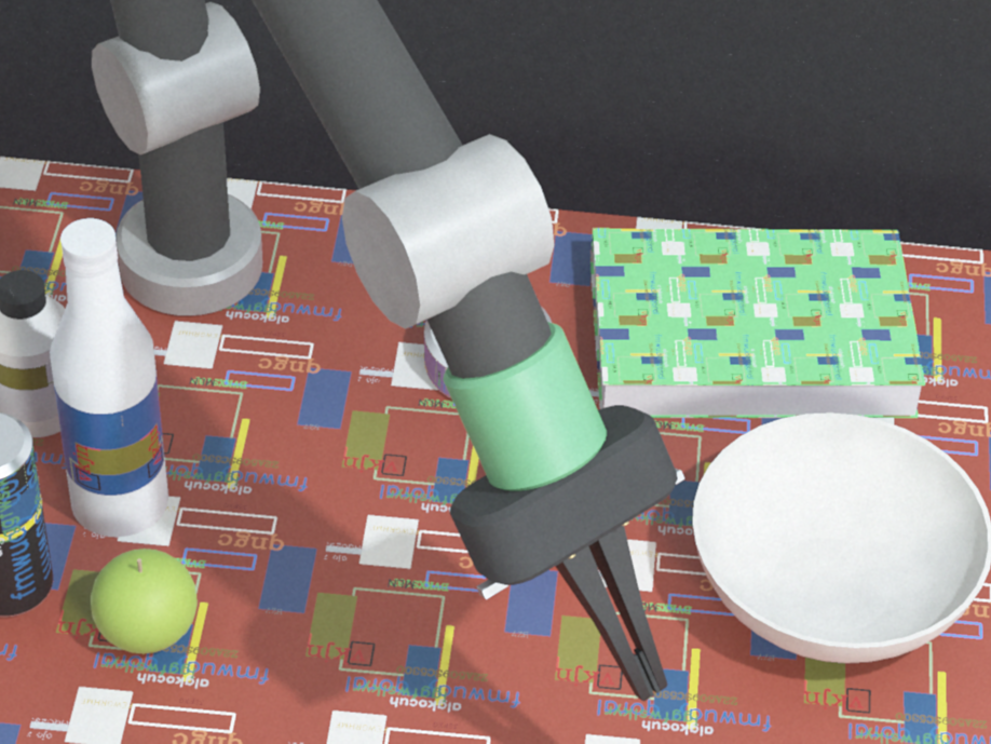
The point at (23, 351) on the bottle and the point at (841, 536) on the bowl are 0.5 meters apart.
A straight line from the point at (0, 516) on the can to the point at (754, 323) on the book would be 0.5 meters long.
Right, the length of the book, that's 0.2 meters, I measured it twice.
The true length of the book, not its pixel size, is 0.2 meters.
